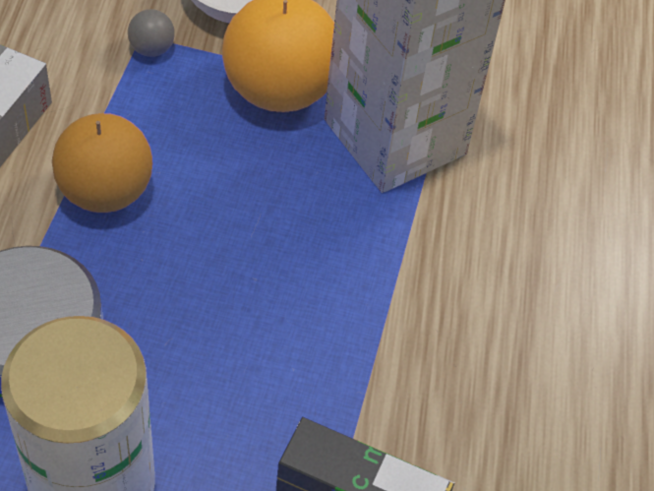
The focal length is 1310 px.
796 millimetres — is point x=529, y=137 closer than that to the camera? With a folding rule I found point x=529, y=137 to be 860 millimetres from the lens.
no
